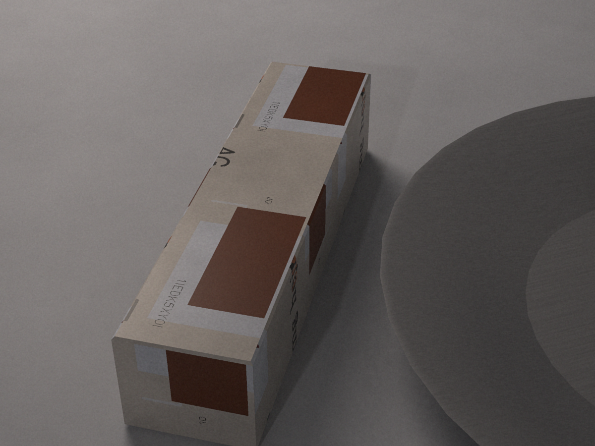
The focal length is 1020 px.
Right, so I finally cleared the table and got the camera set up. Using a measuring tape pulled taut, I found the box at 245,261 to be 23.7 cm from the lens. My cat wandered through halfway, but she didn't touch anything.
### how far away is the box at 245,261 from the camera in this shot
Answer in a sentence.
No need to estimate: it's 23.7 cm.

